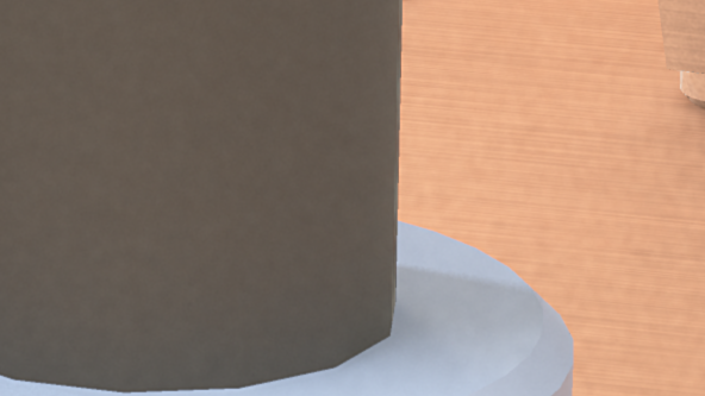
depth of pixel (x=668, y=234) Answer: About 0.845 metres.
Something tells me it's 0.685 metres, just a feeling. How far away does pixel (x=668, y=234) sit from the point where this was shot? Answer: About 0.845 metres.
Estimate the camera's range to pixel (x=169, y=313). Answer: About 0.665 metres.
